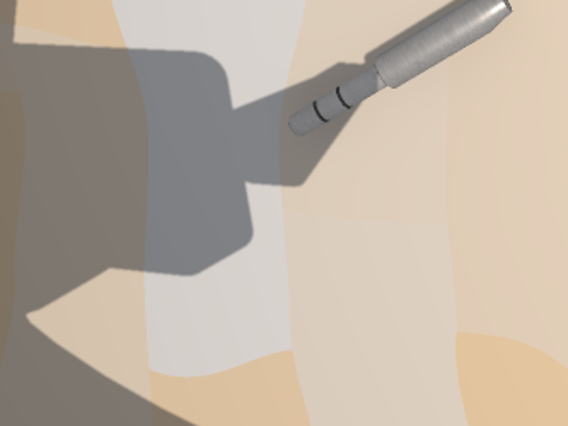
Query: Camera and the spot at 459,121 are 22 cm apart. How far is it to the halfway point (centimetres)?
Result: That comes to 11 cm.
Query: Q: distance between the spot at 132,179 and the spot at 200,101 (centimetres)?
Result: It comes to 3 cm.
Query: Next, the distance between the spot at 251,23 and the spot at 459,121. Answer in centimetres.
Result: It comes to 6 cm.
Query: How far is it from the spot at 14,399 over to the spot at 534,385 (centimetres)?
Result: Straight line: 17 cm.
